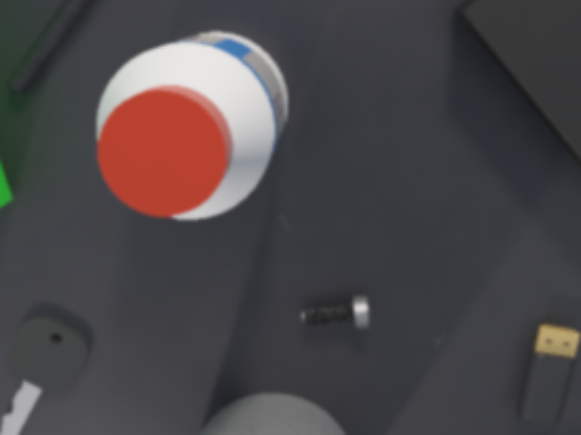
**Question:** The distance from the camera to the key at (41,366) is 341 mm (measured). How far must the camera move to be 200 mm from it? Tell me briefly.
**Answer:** That comes to 141 mm.

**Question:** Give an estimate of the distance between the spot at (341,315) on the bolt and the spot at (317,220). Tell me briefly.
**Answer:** It comes to 36 mm.

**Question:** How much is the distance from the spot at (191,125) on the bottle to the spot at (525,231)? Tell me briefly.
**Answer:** I get 153 mm.

